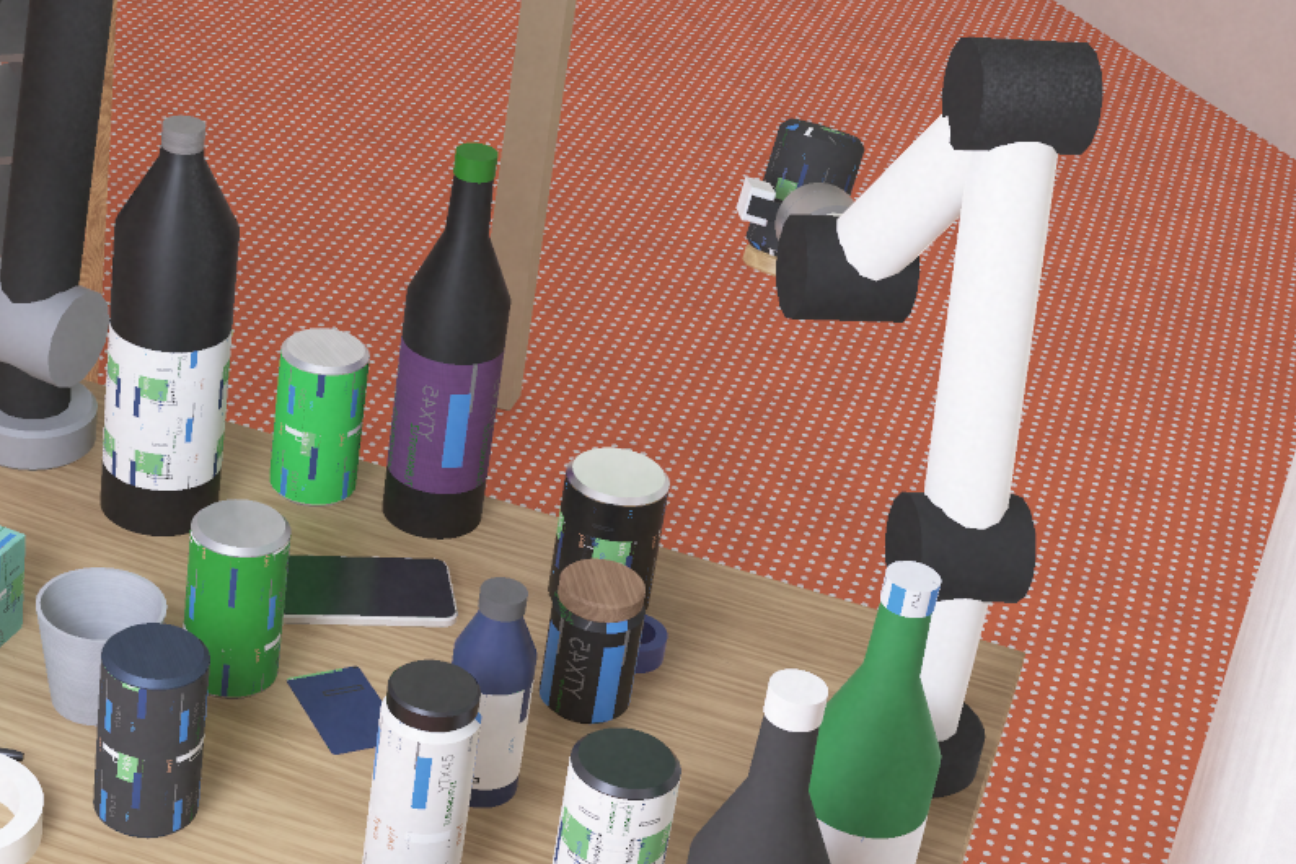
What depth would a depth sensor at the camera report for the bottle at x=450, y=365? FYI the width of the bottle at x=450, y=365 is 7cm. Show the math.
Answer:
Actual size = 7.0 cm (given)
Endpoints: (402, 334), (504, 347)
Size in pixels = sqrt((504 - 402)**2 + (347 - 334)**2) = 103 px
Focal length ~ 2630 px
Depth = focal length * actual size / size in pixels = 2630 * 7.0 / 103 = 178.7 cm
